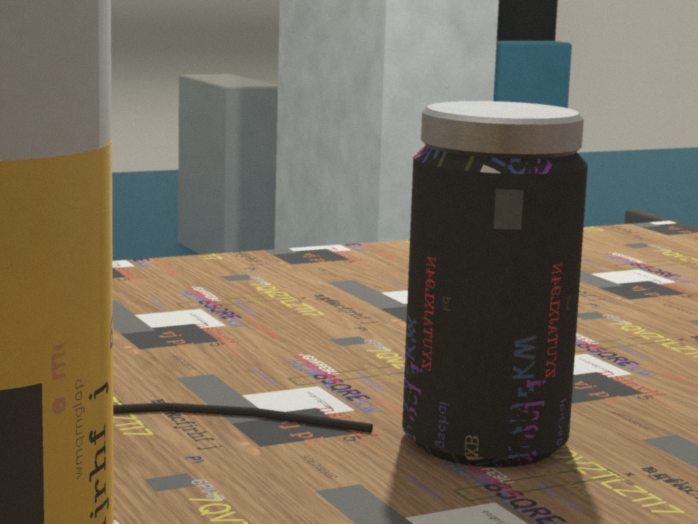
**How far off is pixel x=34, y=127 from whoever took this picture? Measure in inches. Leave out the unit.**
12.1

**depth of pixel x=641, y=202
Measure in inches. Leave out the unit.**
199.3

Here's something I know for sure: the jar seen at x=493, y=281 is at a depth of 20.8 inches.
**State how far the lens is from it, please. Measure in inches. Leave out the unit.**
20.8

